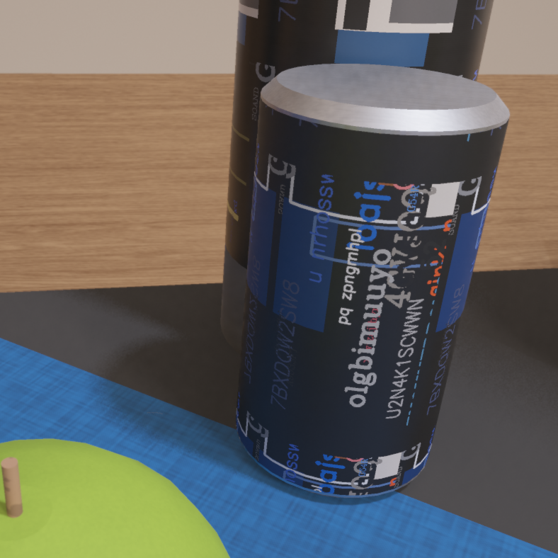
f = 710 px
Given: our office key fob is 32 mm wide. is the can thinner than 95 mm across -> Yep.
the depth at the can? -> 182 mm.
